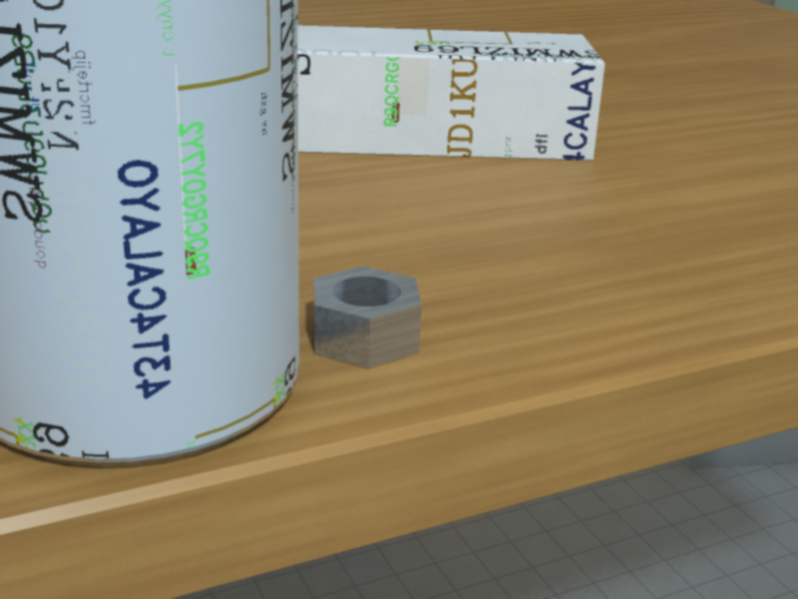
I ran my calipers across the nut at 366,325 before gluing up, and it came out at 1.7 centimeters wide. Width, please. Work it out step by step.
True span ≈ 1.7 cm (your figure)
Answer: 1.7 cm
